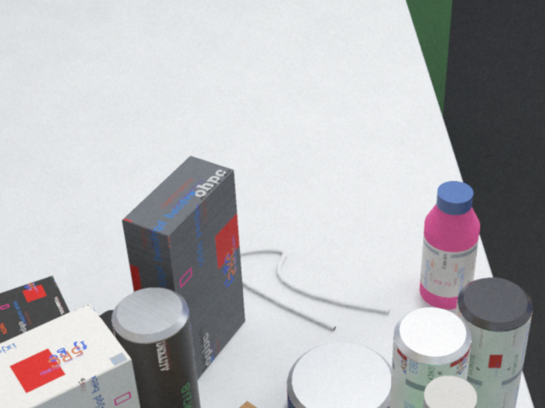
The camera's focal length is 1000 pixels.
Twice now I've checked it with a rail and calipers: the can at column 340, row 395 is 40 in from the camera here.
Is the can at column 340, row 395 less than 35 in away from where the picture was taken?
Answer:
No
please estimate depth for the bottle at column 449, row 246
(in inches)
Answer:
About 43 in
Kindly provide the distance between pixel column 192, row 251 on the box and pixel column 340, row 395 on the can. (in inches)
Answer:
About 8 in
